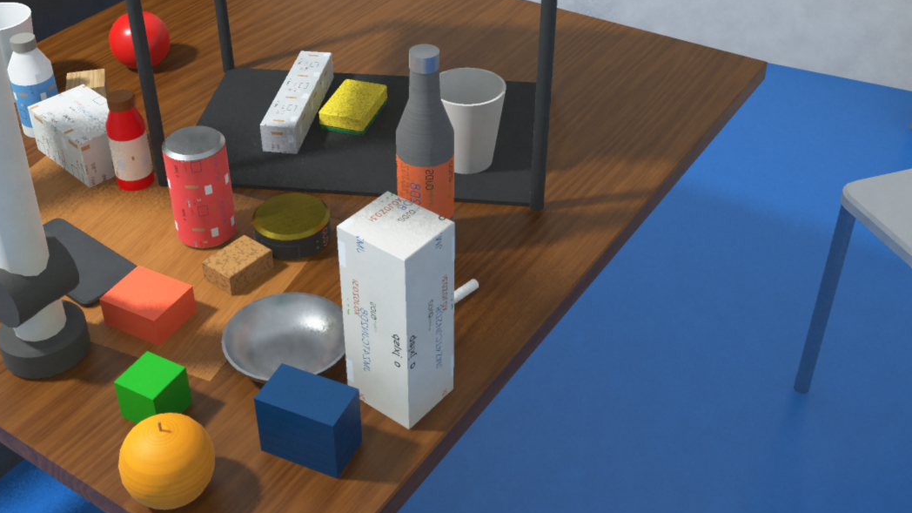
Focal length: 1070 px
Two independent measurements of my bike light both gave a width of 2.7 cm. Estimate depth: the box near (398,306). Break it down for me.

Actual size ~ 9.5 cm
Edges: (343, 310), (454, 310)
Apparent size = 454 - 343 = 111 px
Distance = focal length * actual size / apparent size = 1070 * 9.5 / 111 = 91.6 cm
